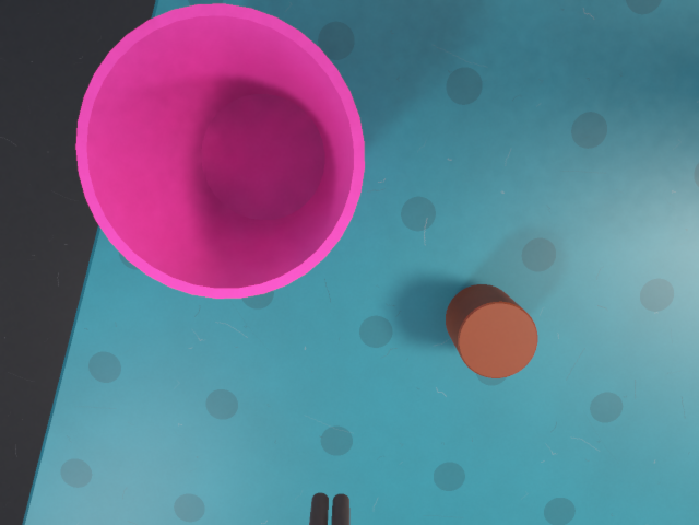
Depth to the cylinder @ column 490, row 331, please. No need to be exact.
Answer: 21 cm
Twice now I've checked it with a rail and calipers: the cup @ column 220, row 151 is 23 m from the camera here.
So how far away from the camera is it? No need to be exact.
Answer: That 23 m doesn't fit this picture. I'd estimate 23 cm.
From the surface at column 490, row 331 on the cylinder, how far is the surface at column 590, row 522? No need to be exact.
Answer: 12 cm
